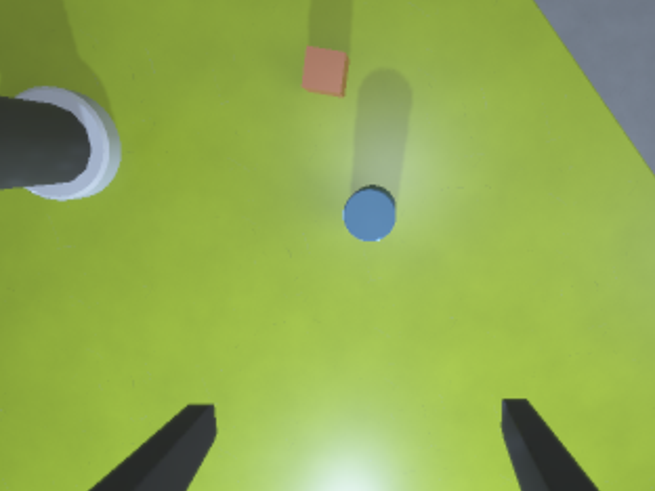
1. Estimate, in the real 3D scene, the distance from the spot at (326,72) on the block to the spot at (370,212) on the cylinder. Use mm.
112
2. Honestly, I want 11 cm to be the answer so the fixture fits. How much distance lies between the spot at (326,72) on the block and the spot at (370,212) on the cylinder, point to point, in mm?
112
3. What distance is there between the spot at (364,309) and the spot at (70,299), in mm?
265
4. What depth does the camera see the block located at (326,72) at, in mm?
373
